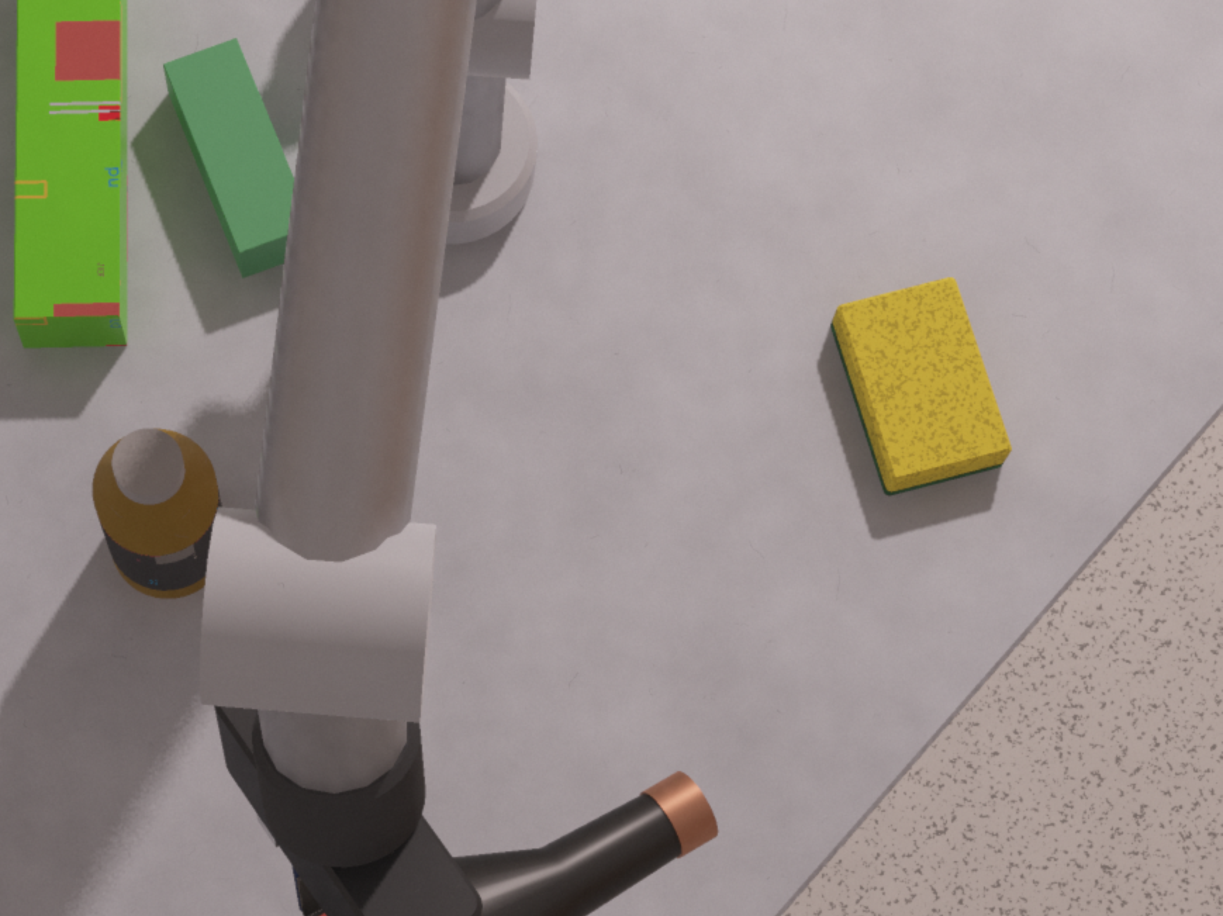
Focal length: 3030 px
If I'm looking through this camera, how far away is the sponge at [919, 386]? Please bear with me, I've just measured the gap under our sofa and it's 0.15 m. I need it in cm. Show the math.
True span ≈ 6.2 cm
Edge pixels: (856, 406), (983, 365)
Span in the image = sqrt((983 - 856)^2 + (406 - 365)^2) = 133 px
Distance from the camera = focal length * true span / span in the image = 3030 * 6.2 / 133 = 141.2 cm
